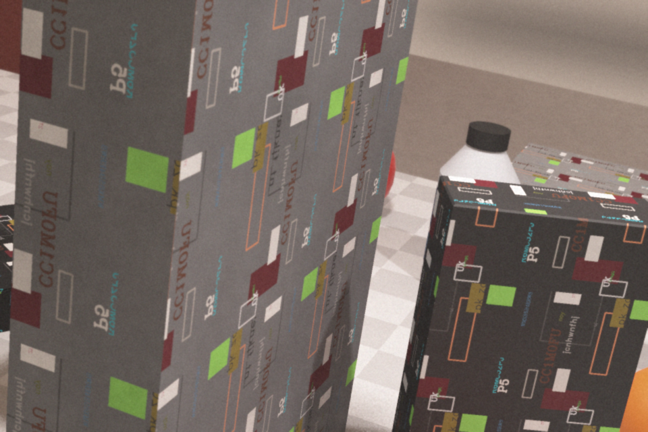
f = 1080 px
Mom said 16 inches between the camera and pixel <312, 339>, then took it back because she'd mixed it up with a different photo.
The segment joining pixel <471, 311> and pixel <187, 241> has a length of 6 inches.
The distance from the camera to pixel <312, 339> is 19 inches.
